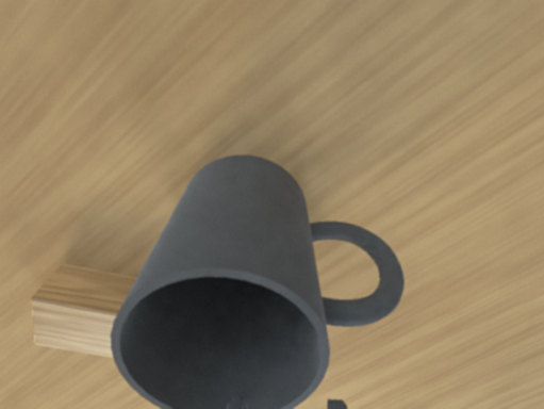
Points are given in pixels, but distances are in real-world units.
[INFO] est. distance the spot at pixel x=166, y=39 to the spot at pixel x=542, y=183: 215 millimeters.
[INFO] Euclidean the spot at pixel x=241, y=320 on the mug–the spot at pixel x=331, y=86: 126 millimeters.
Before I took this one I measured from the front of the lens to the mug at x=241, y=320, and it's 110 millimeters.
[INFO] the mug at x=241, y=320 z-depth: 110 millimeters.
